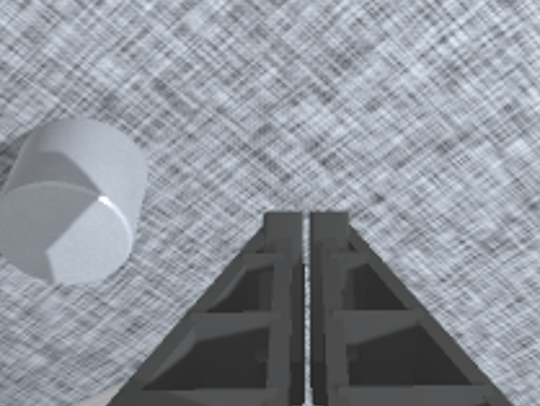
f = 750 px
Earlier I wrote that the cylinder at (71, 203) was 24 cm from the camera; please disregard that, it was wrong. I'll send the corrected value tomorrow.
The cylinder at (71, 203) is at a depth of 19.3 cm.
